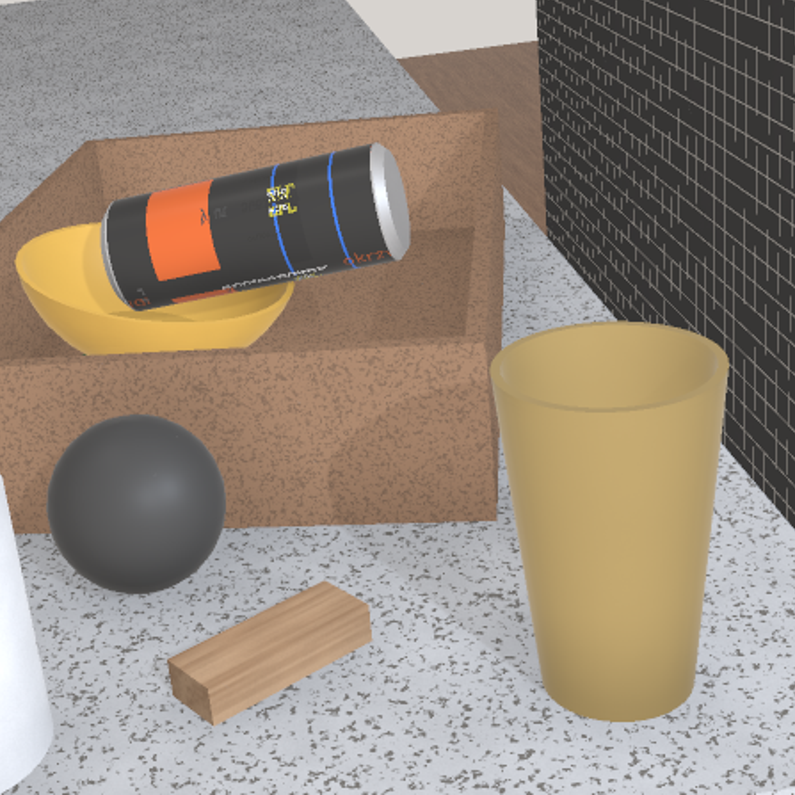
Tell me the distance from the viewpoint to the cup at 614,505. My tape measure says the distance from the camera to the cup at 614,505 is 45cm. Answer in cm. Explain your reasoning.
Distance from the camera ≈ 45.0 cm (from the question)
There's nothing to calculate: the depth is 45.0 cm.
